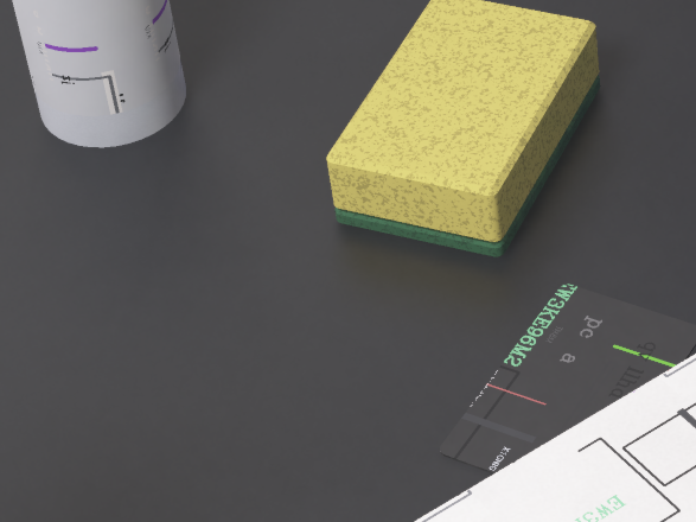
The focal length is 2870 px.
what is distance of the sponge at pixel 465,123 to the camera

99.3 cm

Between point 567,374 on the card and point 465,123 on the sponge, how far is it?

10.4 cm

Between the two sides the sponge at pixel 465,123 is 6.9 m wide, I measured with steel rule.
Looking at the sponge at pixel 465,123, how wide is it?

It looks closer to 6.9 cm, so I'd double-check that 6.9 m.

